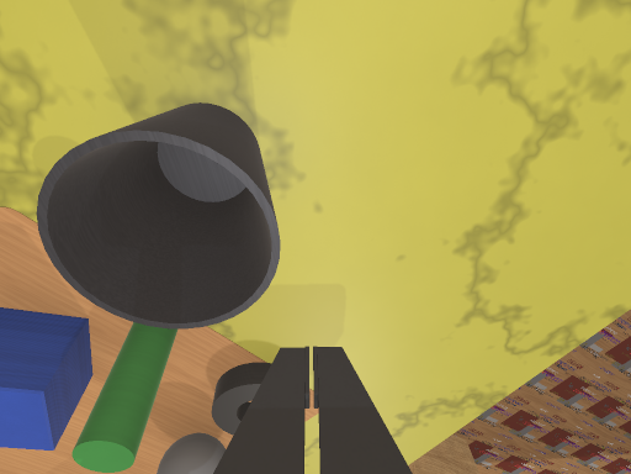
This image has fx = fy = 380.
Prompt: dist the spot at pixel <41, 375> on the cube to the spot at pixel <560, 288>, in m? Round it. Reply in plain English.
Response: In the real scene, the spot at pixel <41, 375> on the cube and the spot at pixel <560, 288> are separated by 0.33 m, point to point.

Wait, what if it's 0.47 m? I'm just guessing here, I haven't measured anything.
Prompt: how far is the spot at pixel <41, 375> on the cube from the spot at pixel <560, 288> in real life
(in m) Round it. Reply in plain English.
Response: Measured in 3D, the distance from the spot at pixel <41, 375> on the cube to the spot at pixel <560, 288> is 0.33 m.

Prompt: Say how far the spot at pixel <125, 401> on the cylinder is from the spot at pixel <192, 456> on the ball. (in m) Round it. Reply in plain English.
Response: The distance from the spot at pixel <125, 401> on the cylinder to the spot at pixel <192, 456> on the ball is 0.13 m.

